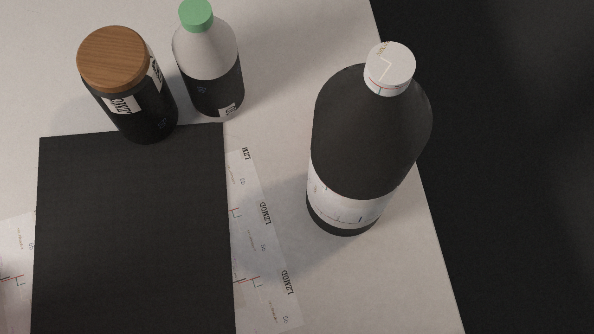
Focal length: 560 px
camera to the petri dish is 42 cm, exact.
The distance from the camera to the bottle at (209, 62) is 53.8 cm.
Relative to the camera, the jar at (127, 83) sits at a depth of 51.8 cm.
